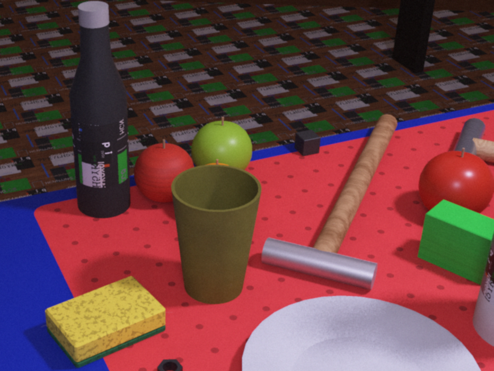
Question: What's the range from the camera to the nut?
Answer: 29.4 inches

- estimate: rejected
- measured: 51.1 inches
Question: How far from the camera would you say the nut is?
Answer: 51.1 inches

